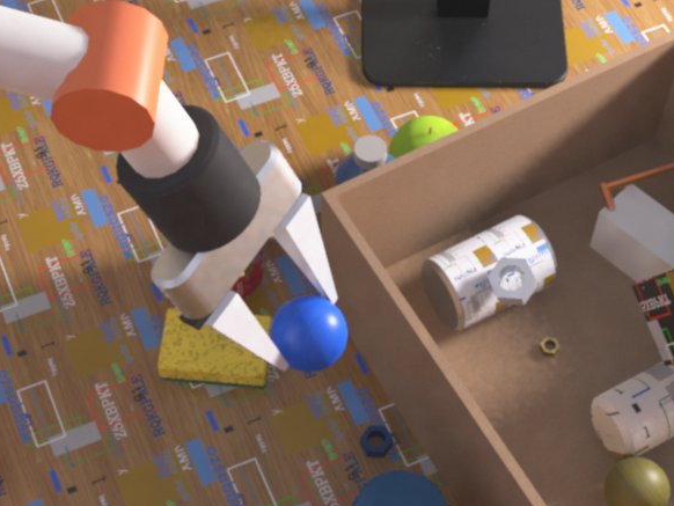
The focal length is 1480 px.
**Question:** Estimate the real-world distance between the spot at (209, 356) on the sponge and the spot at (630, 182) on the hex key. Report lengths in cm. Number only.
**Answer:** 43.4

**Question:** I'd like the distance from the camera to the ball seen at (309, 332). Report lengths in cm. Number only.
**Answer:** 105.9

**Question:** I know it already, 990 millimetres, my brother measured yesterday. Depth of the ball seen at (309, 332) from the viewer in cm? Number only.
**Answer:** 99

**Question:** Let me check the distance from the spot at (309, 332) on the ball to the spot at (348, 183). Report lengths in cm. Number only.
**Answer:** 24.7

